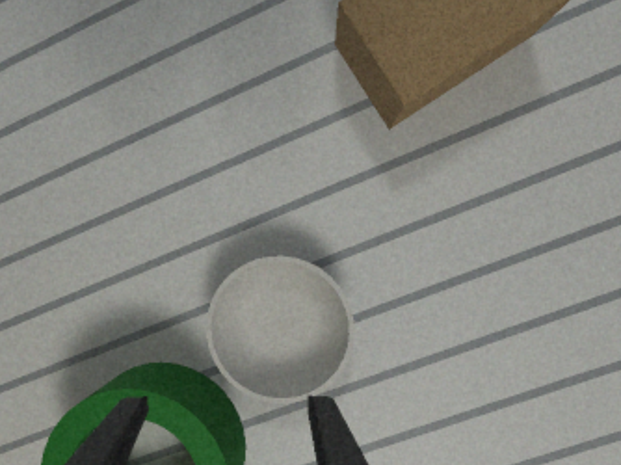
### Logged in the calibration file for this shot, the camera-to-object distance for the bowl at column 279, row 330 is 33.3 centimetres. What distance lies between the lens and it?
33.3 centimetres

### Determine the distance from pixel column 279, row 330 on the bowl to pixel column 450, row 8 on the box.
24.7 centimetres

